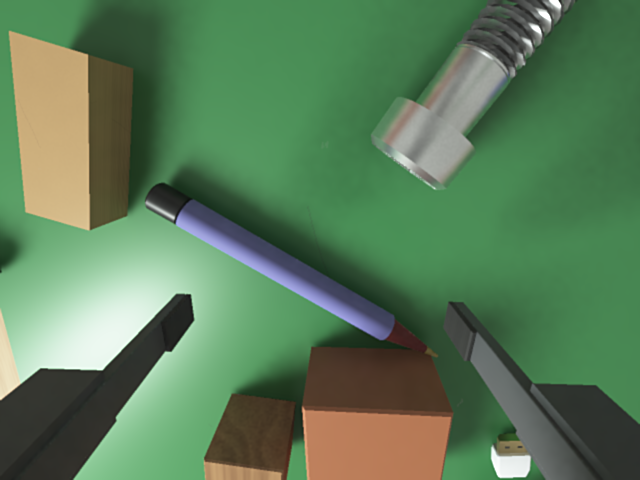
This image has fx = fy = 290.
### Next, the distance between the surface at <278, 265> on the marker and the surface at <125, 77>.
0.09 m

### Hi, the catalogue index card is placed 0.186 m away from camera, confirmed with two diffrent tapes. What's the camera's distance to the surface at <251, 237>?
0.12 m

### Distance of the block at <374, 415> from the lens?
0.111 m

